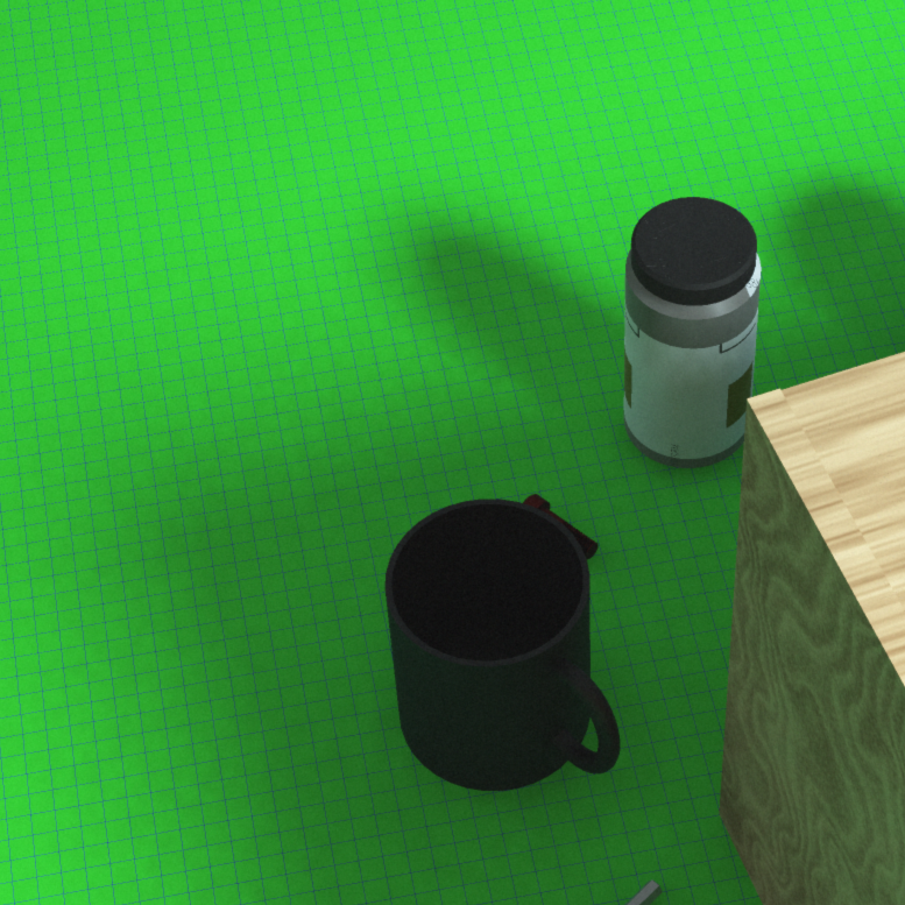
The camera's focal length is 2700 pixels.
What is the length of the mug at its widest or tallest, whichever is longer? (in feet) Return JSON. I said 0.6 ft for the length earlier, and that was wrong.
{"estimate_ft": 0.4}
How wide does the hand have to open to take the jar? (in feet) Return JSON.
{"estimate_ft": 0.2}
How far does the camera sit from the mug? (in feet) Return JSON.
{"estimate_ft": 4.2}
